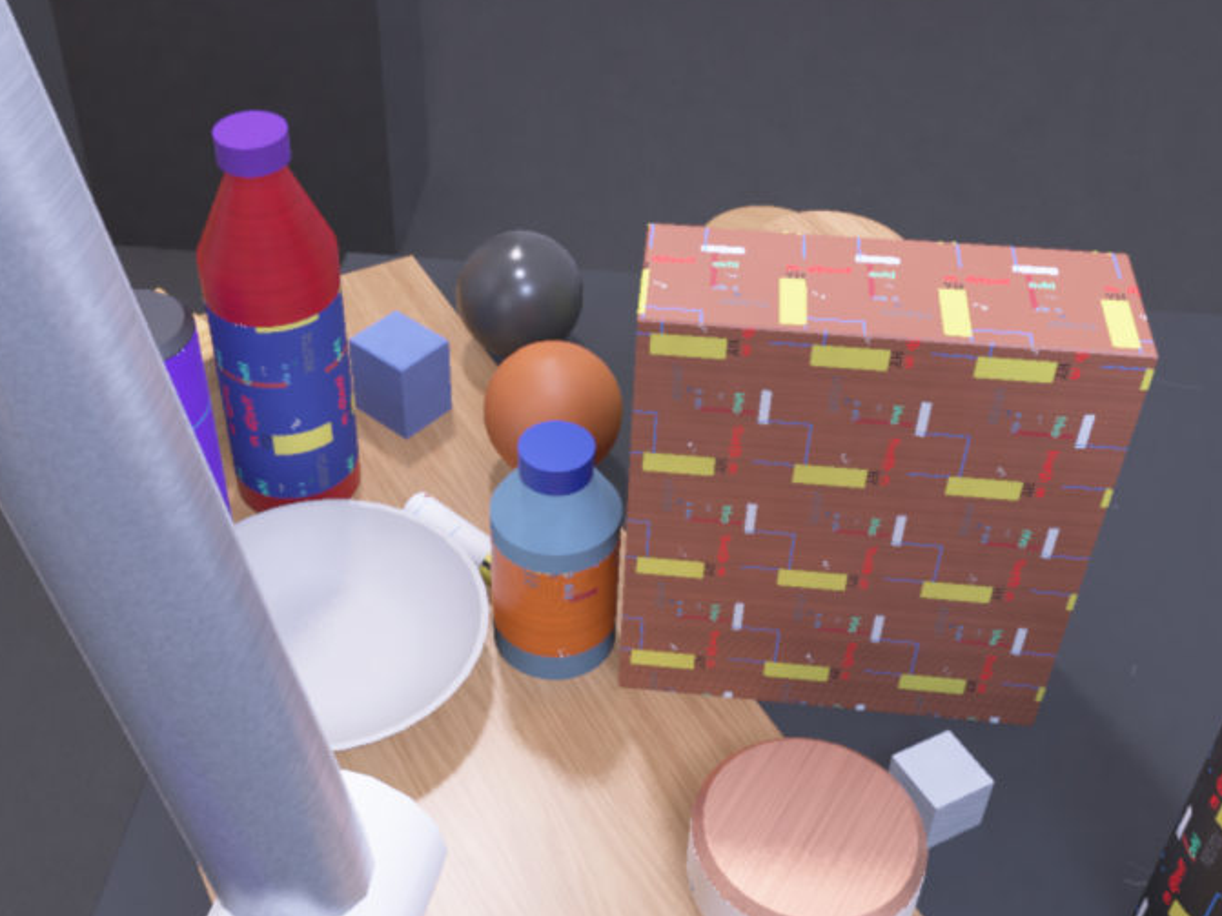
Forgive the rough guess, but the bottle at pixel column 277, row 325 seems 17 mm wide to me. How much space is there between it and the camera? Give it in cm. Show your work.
Actual size ≈ 5.7 cm
Edge pixels: (209, 318), (340, 299)
Size in the image = √((340 − 209)² + (318 − 299)²) = 132 px
Focal length ≈ 1530 px
Depth = focal length × actual size ÷ size in the image = 1530 × 5.7 ÷ 132 = 66.1 cm
